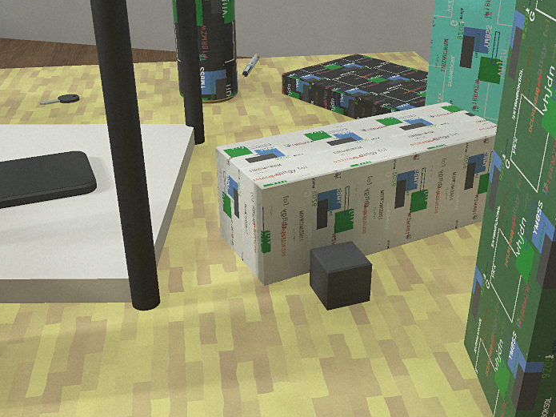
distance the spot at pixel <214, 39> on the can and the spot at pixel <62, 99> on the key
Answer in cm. 18.4 centimetres.
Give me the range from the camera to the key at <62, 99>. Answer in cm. 74.5 centimetres.
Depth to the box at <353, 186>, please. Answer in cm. 42.5 centimetres.
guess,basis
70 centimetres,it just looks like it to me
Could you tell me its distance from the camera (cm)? 42.5 centimetres.
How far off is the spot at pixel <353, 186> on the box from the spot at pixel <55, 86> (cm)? 50.1 centimetres.
